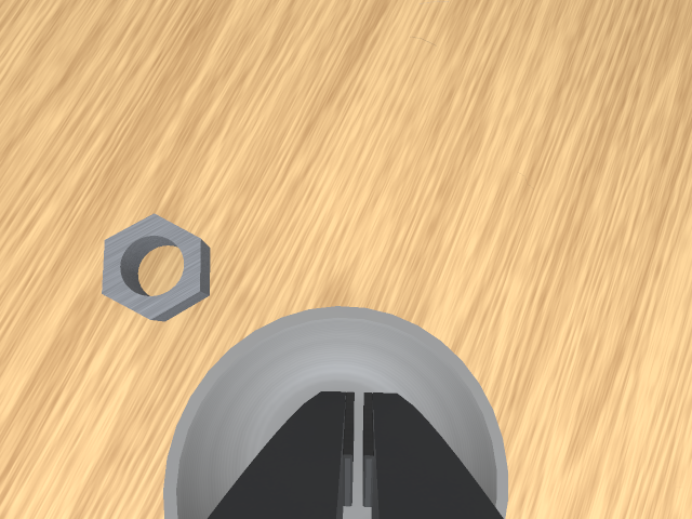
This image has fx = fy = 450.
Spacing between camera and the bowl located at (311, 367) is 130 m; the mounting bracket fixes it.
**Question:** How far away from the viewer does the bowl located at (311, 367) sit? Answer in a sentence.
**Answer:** About 129 mm, going by the photo. Is 130 m a typo?

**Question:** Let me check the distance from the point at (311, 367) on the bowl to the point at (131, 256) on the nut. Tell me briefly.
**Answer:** About 61 mm.

